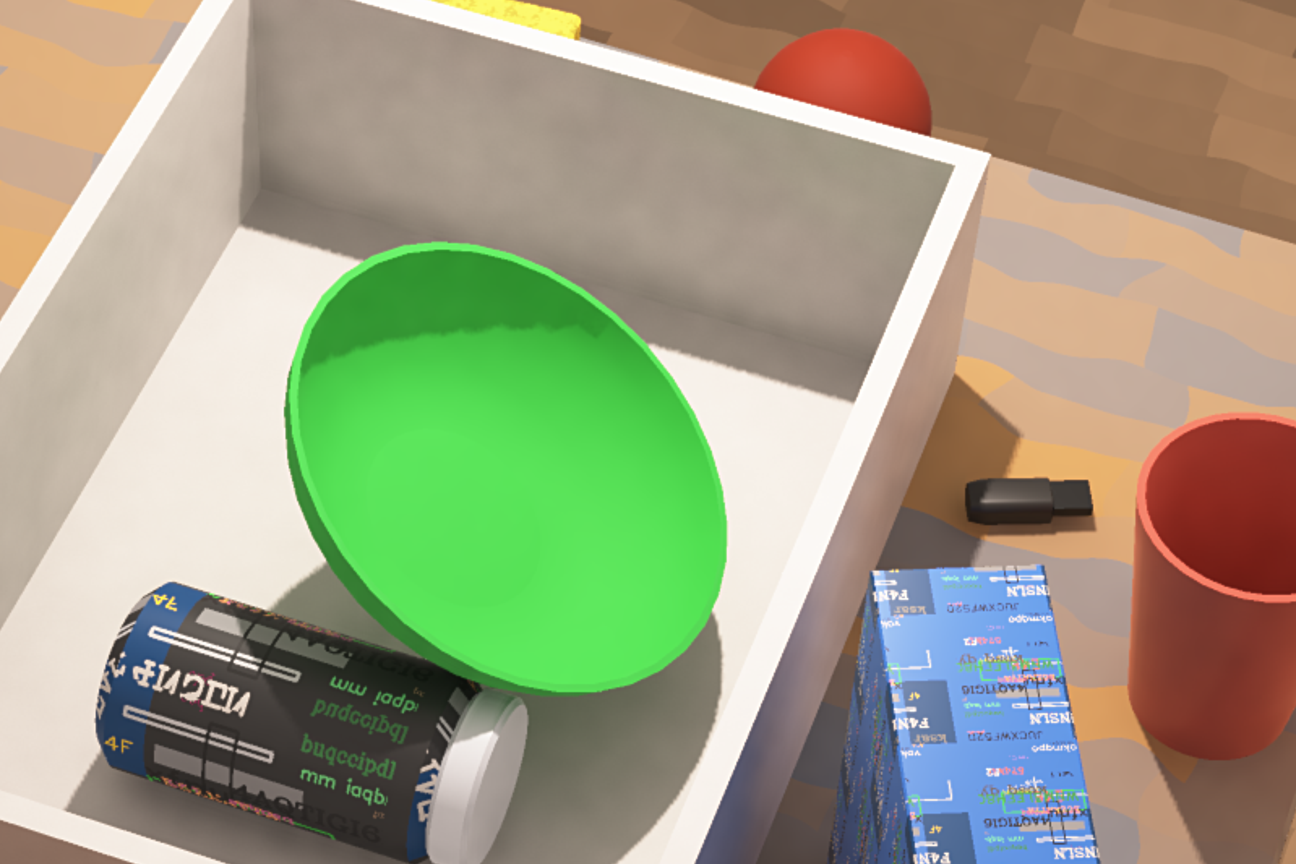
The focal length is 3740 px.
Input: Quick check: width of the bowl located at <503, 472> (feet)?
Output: 0.6 feet
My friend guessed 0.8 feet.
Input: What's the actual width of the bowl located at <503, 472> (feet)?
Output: 0.6 feet
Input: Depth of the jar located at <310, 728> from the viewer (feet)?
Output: 4.2 feet
